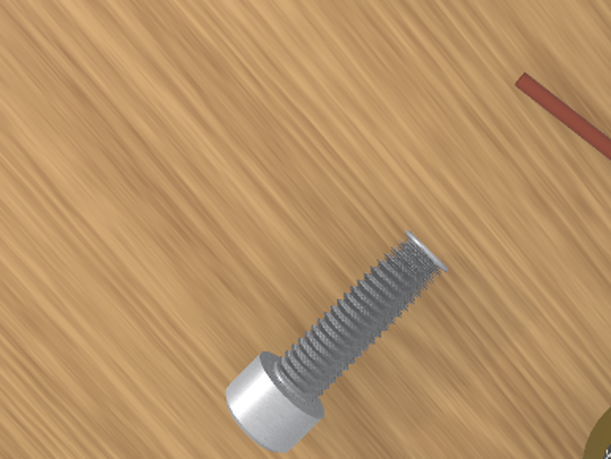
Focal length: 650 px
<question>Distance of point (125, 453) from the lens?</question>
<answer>247 mm</answer>
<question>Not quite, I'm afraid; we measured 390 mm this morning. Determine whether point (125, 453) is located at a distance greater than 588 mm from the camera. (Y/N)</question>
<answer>N</answer>
